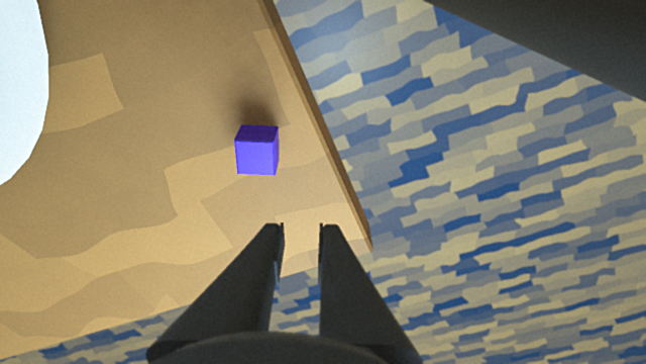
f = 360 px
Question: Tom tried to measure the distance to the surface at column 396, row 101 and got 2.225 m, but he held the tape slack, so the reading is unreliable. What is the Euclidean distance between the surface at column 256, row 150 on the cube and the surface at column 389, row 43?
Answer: 0.862 m.

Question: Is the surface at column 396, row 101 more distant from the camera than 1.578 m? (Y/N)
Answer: N.

